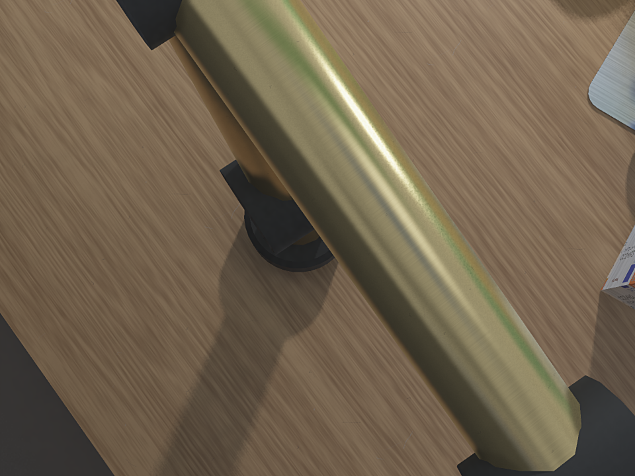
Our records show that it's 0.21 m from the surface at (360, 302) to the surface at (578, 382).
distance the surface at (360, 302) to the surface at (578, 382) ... 0.21 m.
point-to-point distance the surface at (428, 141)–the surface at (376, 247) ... 0.25 m.
